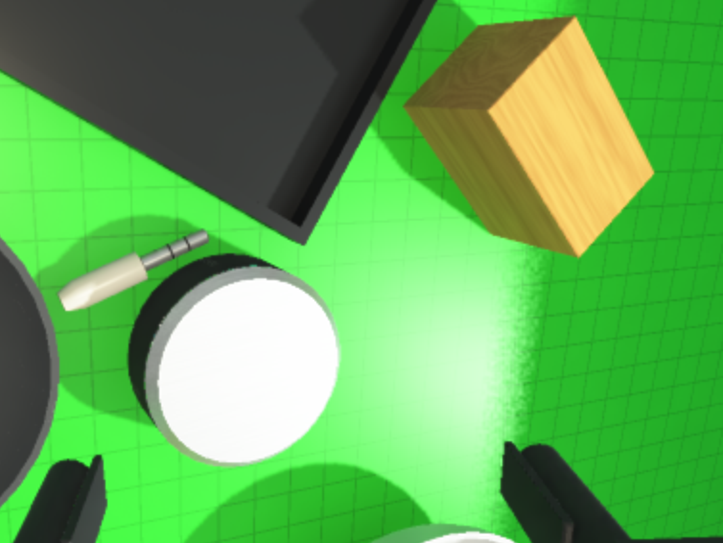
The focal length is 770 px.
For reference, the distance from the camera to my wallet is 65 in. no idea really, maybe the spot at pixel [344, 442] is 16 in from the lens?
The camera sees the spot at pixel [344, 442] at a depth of 14.8 in.
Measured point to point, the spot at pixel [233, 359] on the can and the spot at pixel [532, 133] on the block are 5.8 in apart.
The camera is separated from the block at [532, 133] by 12.5 in.
